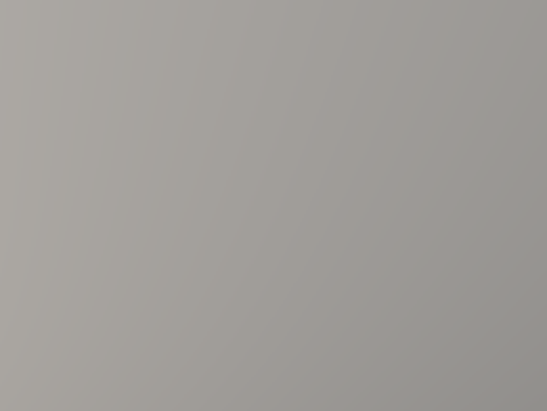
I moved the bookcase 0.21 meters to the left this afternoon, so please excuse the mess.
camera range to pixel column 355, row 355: 0.605 meters
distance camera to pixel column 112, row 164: 0.483 meters
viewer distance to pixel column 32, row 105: 0.455 meters
